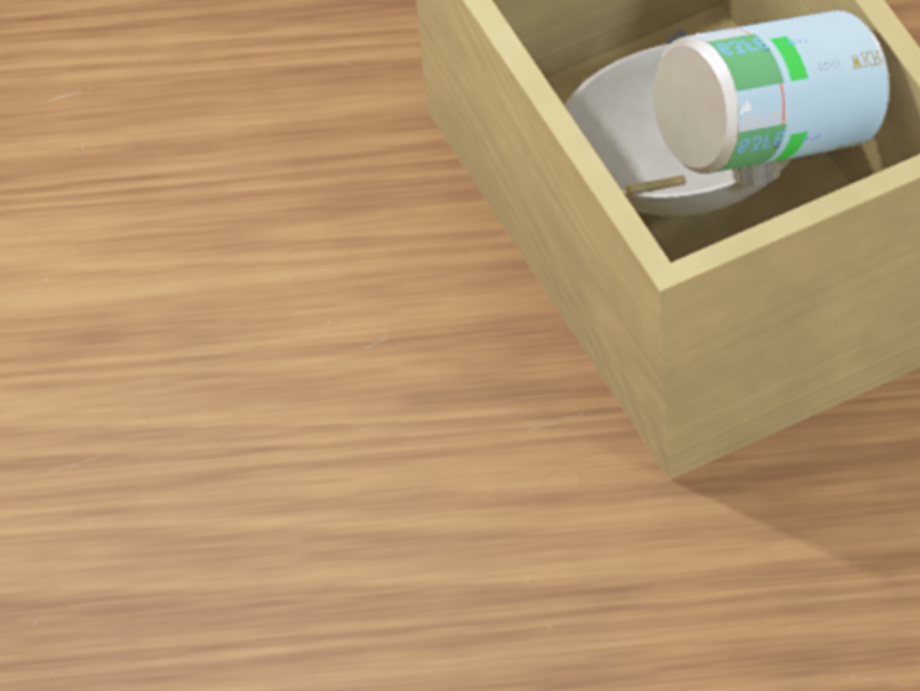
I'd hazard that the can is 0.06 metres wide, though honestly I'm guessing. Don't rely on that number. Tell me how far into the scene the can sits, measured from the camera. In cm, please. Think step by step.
True span ~ 7.2 cm
Opposite edges: (760, 25), (782, 158)
Span in pixels = sqrt((782 - 760)**2 + (158 - 25)**2) = 135 px
Focal length ~ 4980 px
Distance = focal length * true span / span in pixels = 4980 * 7.2 / 135 = 265.6 cm
